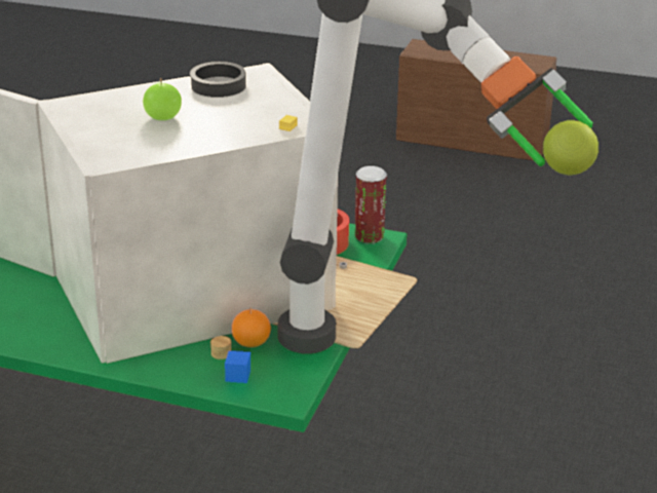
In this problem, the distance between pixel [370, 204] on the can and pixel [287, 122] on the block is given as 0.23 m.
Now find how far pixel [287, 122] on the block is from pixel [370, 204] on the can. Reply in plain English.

According to the information above, 0.23 m.

